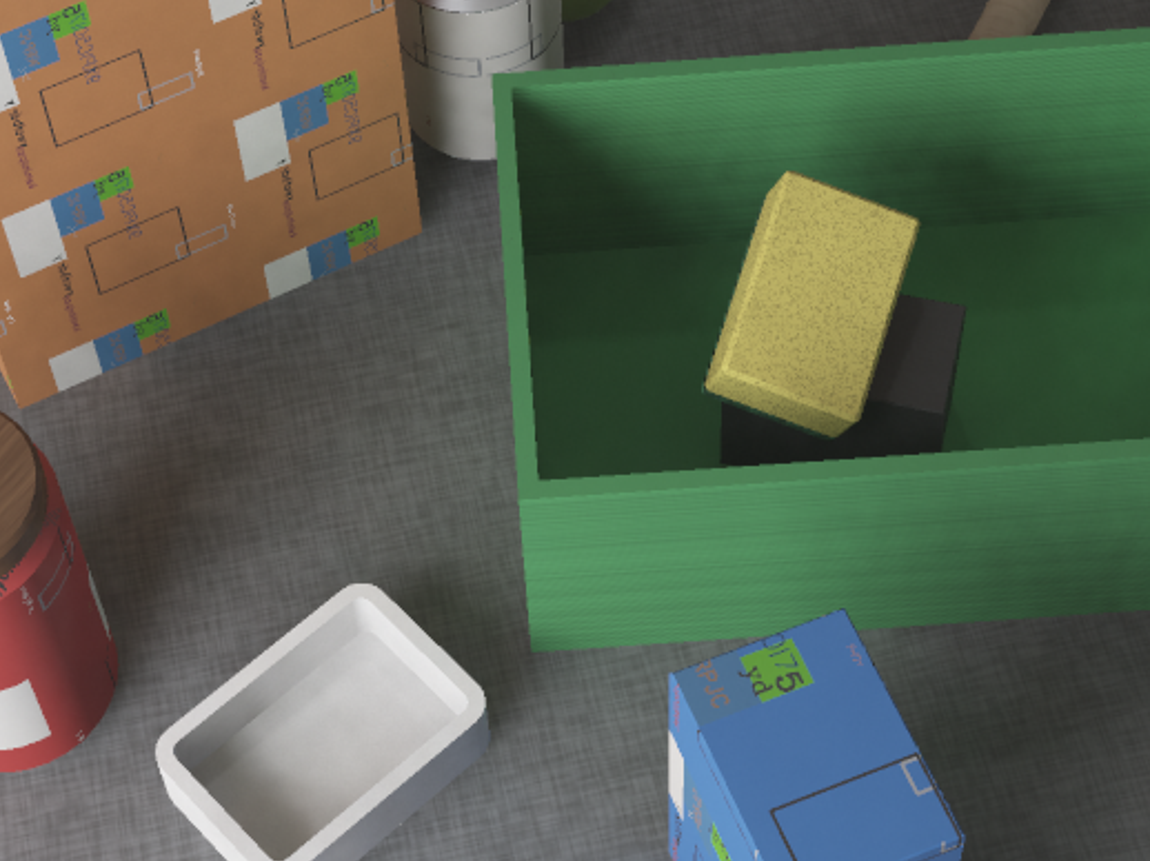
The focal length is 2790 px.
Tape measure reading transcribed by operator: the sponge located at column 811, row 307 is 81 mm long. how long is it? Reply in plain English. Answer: 81 mm.
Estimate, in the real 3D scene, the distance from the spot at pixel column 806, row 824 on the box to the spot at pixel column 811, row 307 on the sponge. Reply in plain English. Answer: I get 206 mm.
